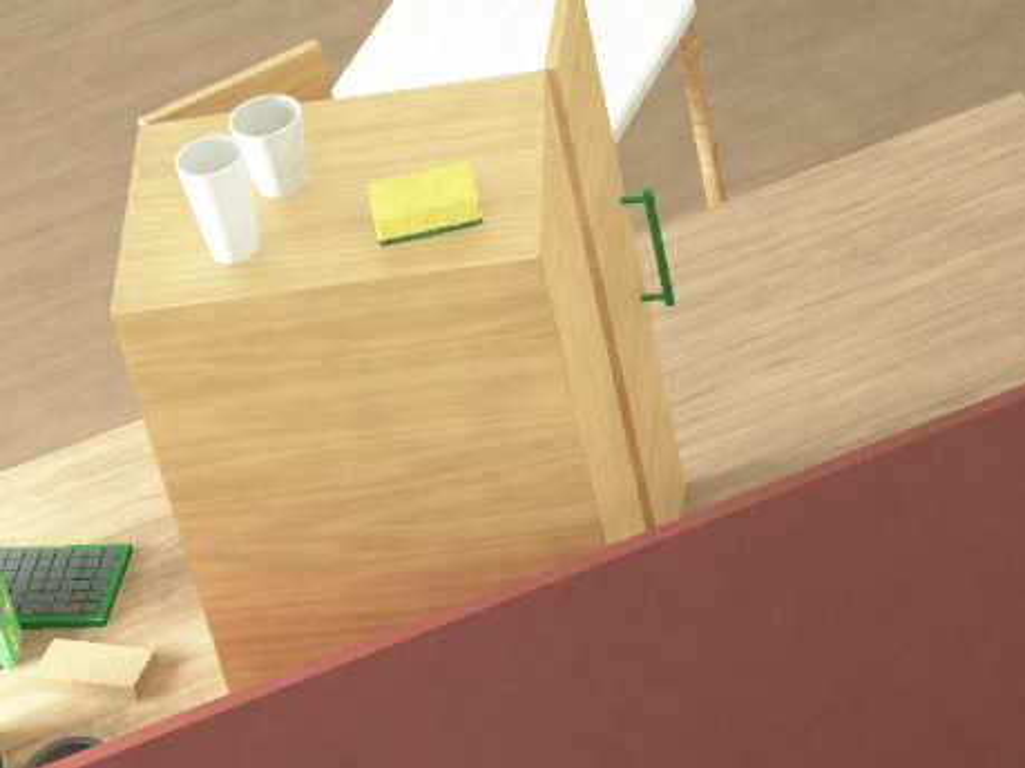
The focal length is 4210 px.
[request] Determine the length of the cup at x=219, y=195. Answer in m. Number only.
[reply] 0.12
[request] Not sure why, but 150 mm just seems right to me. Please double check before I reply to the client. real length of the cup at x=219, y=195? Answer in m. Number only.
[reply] 0.12
